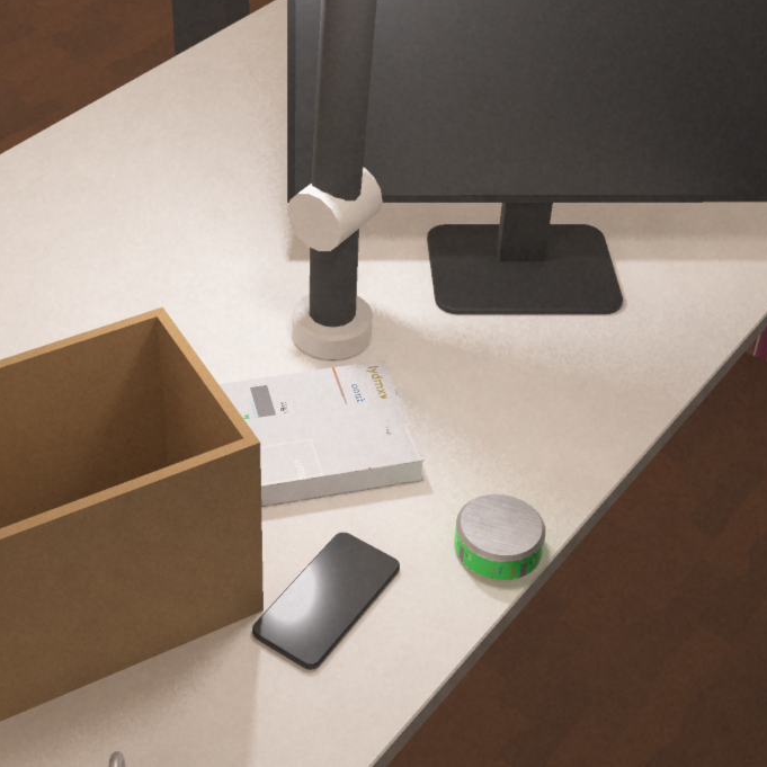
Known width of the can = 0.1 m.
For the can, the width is 0.1 m.
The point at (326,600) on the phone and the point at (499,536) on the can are 0.21 m apart.
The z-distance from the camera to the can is 1.61 m.
